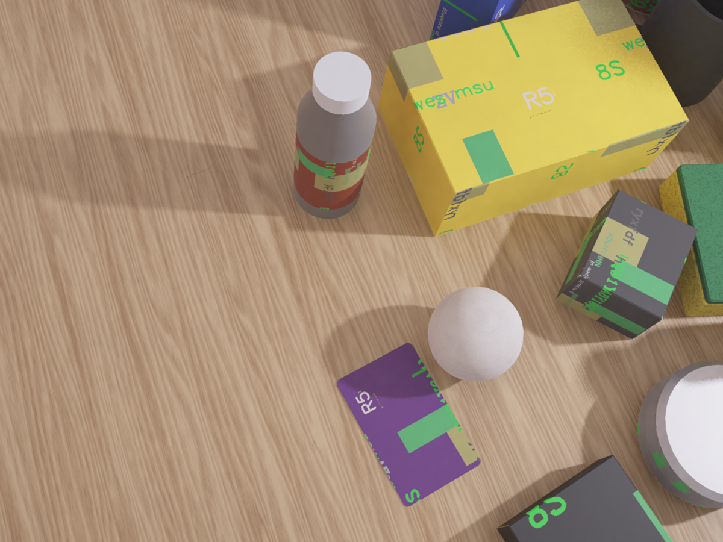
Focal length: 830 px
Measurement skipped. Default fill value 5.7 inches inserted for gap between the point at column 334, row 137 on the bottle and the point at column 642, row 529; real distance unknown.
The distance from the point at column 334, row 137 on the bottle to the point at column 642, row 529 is 11 inches.
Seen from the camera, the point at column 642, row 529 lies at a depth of 18.5 inches.
